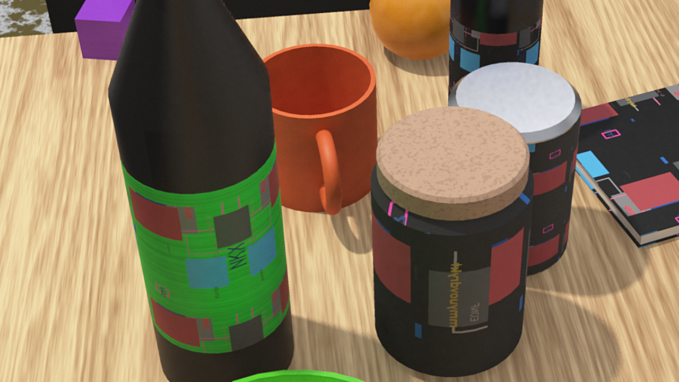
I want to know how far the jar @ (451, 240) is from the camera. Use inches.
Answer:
24.2 inches
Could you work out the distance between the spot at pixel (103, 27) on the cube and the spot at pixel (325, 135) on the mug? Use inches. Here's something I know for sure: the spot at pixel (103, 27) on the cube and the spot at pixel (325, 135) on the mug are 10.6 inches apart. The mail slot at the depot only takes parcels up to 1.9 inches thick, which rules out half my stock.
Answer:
10.6 inches
